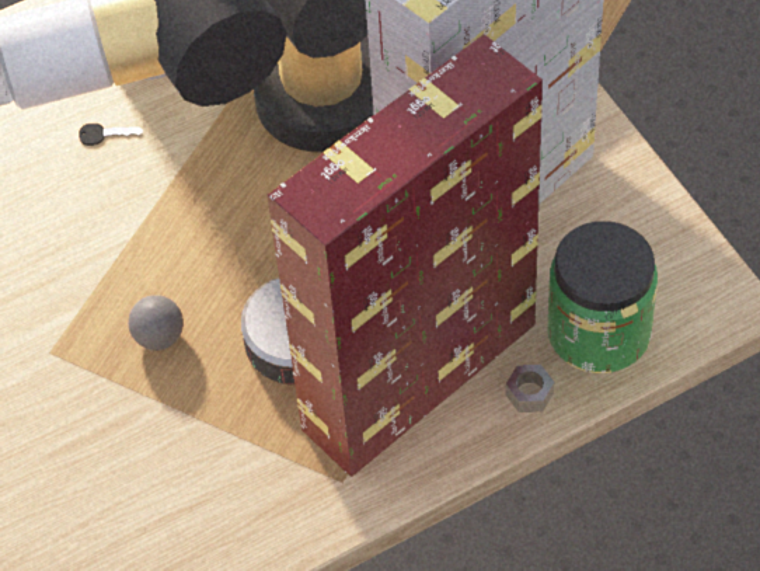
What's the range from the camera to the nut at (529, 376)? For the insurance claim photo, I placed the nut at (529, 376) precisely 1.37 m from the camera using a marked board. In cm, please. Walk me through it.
Depth ≈ 137.0 cm (as stated)
There's nothing to calculate: the depth is 137.0 cm.
